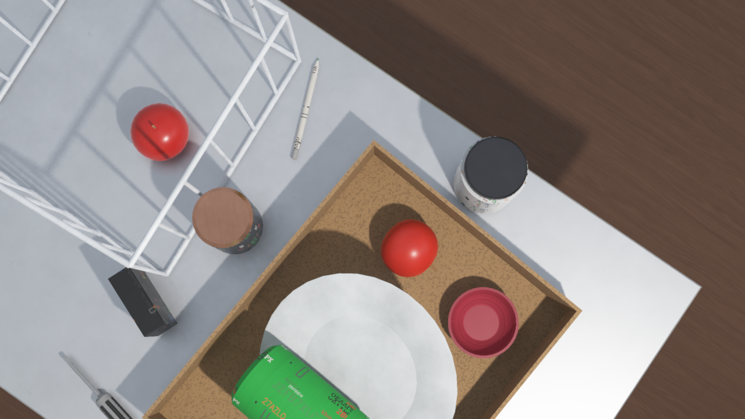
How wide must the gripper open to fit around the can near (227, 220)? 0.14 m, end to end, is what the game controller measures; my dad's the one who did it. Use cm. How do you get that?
Depth ≈ 127.7 cm
Edges: (206, 242), (248, 200)
Apparent span = √((248 - 206)² + (242 - 200)²) = 59 px
Focal length ≈ 1190 px
True span = depth · apparent span / focal length = 127.7 · 59 / 1190 = 6.3 cm
